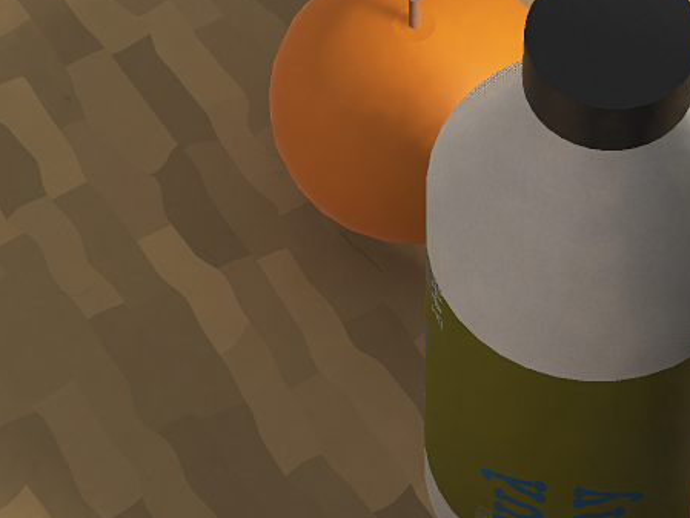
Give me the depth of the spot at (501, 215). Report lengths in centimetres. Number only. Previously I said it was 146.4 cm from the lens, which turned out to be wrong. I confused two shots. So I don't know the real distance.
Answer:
53.9
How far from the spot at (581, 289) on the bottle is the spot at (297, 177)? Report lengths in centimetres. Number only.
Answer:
13.6
